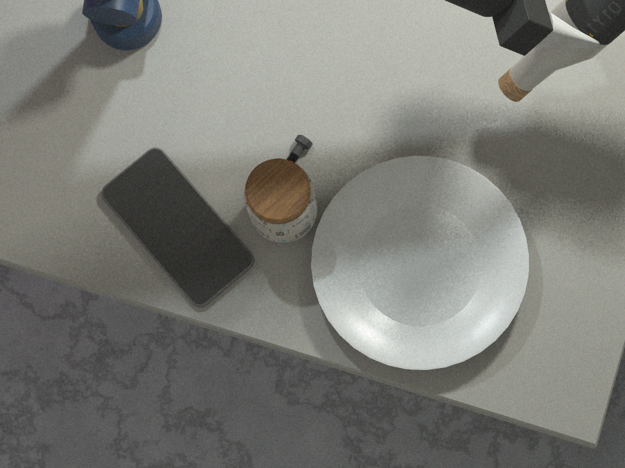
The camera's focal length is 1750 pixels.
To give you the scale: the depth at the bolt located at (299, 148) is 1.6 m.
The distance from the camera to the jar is 1.51 m.
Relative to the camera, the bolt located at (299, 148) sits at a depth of 1.6 m.
